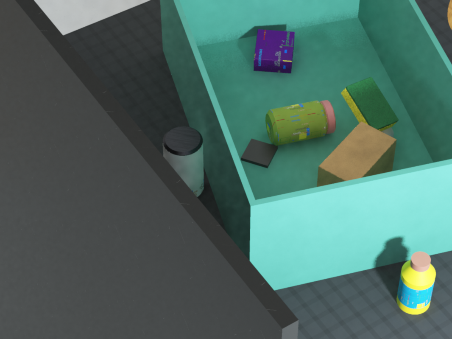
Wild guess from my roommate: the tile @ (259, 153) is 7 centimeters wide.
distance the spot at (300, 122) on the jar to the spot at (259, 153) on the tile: 9 centimeters
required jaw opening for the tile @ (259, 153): 5 centimeters
